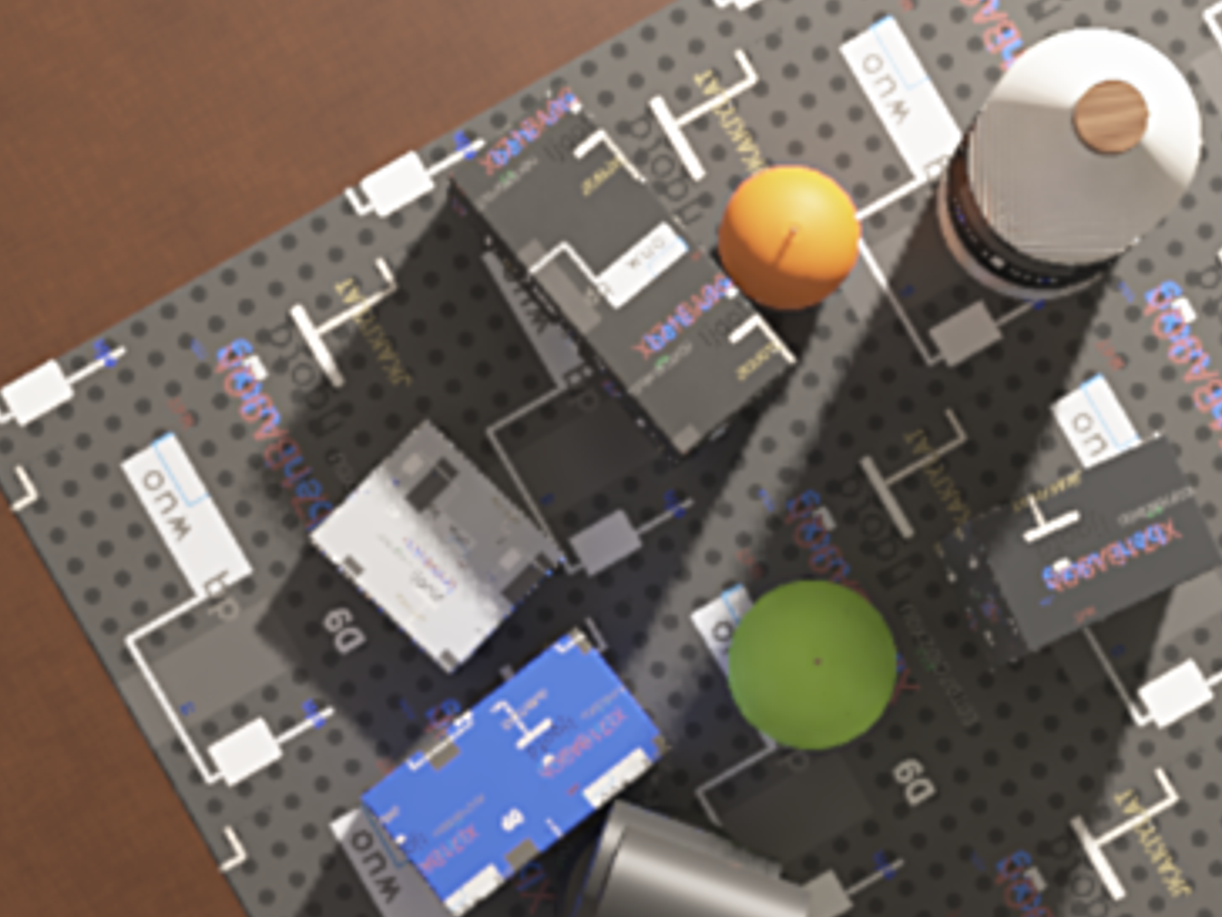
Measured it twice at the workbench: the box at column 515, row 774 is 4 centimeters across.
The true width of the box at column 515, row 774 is 4 centimeters.
